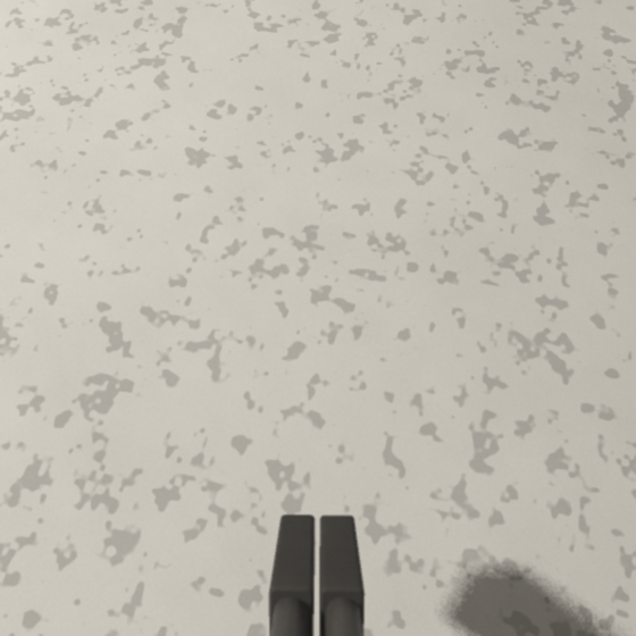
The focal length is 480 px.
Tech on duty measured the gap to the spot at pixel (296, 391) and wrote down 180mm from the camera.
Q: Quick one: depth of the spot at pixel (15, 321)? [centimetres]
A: 19 cm.
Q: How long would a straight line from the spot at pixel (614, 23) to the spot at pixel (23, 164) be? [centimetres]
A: 30 cm.
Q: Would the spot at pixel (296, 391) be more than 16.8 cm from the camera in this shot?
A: Yep.
